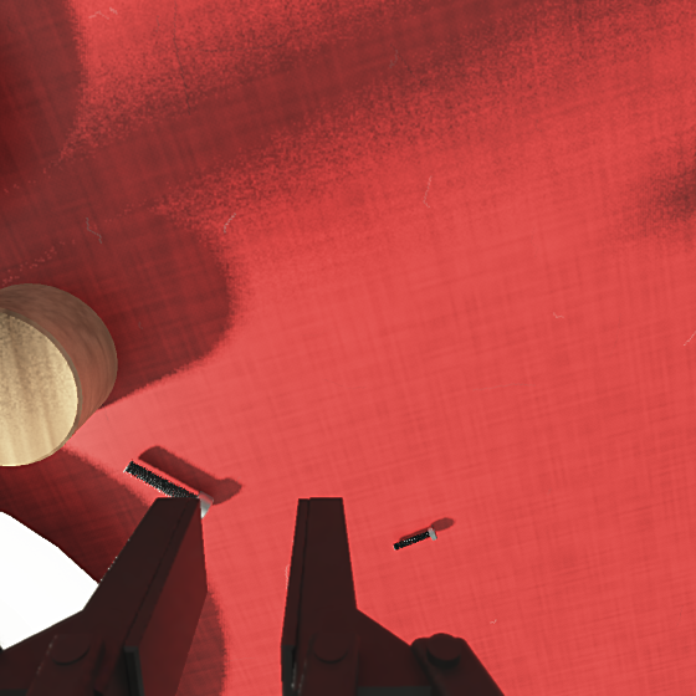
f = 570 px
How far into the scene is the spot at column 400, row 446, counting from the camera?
About 8.4 inches

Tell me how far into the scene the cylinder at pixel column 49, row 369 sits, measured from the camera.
About 6.6 inches

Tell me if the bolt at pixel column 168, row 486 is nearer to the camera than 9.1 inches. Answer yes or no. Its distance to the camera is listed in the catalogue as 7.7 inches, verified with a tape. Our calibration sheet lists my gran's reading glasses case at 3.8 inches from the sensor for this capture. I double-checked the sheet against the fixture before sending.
Yes

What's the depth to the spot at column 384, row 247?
About 7 inches

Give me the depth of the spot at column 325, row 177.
About 6.7 inches

